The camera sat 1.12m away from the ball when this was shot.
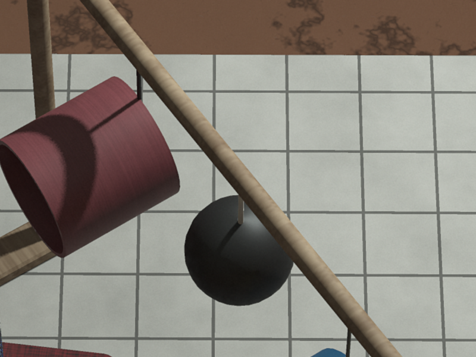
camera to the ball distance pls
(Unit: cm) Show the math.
Distance from the camera: about 112.0 cm (your figure)
There's nothing to calculate: the depth is 112.0 cm.
